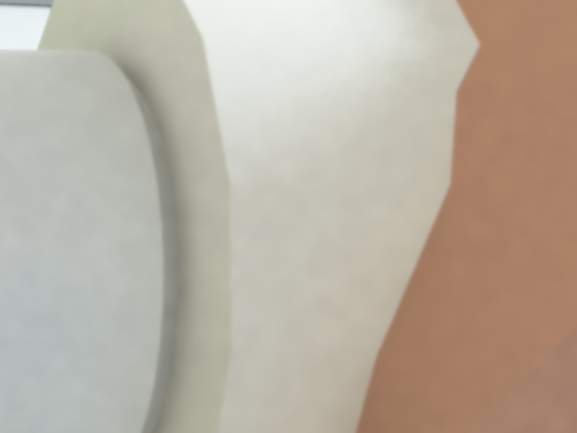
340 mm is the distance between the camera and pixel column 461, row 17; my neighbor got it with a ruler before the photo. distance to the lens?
340 mm

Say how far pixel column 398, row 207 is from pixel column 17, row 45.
approx. 1482 mm

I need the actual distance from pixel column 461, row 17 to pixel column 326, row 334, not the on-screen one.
approx. 36 mm

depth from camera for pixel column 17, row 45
approx. 1798 mm

